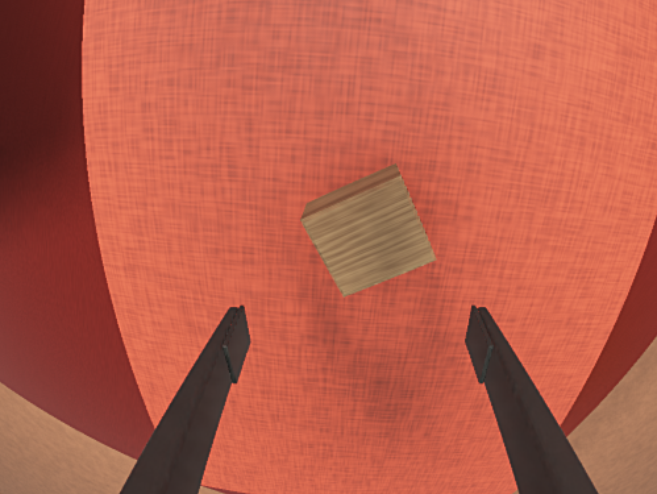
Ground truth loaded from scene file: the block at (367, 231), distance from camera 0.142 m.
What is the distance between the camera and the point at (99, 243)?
Approx. 0.179 m
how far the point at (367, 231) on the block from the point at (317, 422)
Approx. 0.141 m
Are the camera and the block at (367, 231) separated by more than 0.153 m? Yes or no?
No
